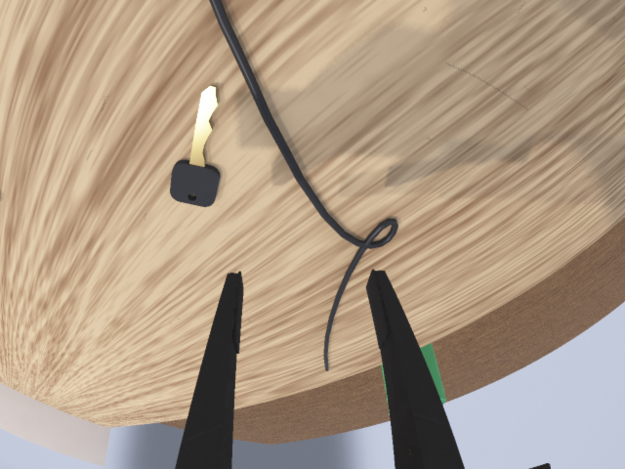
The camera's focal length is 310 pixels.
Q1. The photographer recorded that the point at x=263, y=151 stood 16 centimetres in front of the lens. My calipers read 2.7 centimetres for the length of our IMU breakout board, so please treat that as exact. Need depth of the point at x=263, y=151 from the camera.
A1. 16 centimetres

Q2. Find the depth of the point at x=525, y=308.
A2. About 249.5 centimetres

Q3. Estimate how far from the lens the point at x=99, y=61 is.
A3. About 10.9 centimetres

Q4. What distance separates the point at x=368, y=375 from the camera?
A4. About 309.9 centimetres

